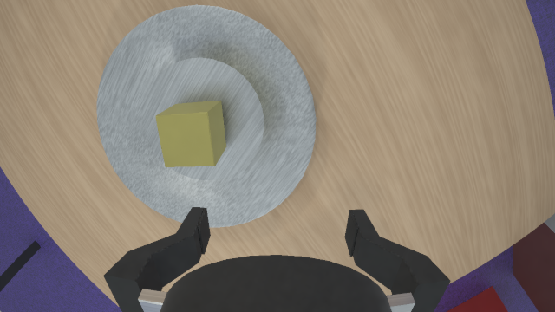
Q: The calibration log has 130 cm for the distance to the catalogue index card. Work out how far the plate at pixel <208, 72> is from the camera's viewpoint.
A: 24.2 cm
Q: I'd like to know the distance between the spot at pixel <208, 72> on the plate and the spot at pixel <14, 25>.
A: 28 cm
